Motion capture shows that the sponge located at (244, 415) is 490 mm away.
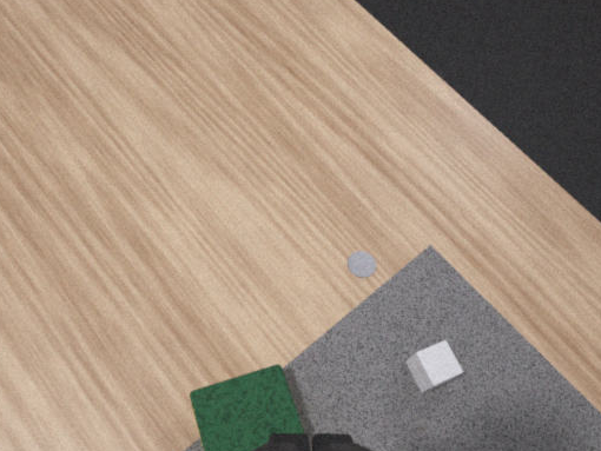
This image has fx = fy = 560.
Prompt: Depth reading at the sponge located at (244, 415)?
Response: The depth is 490 mm.

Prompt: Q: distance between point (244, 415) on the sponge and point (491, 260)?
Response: It comes to 337 mm.

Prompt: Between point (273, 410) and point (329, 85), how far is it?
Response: It comes to 429 mm.

